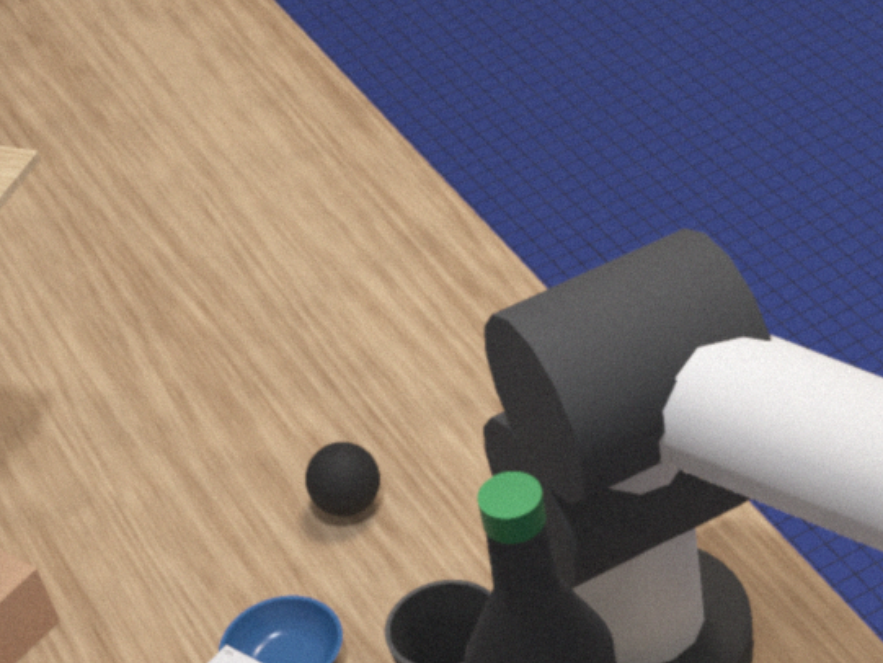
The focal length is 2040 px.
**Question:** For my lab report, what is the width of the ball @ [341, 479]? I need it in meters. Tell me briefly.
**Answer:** That'd be about 0.05 m.

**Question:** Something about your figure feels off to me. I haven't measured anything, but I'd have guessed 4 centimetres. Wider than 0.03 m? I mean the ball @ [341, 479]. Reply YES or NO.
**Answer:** YES.

